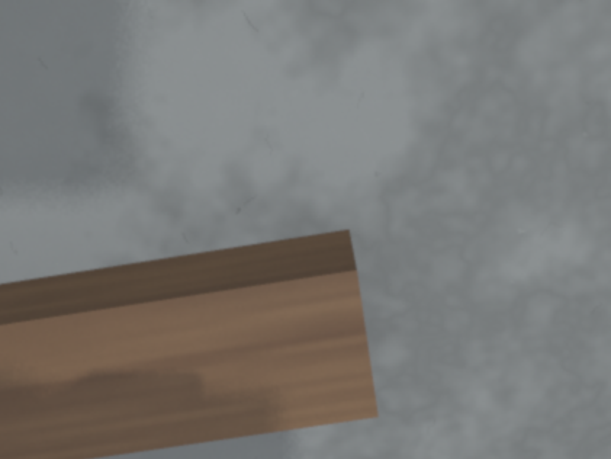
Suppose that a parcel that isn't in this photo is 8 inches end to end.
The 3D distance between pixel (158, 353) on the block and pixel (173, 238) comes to 0.8 inches.
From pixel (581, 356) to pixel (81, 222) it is 3.8 inches.
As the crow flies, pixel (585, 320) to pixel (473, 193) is 1.4 inches.
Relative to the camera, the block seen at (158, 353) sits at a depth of 5.2 inches.
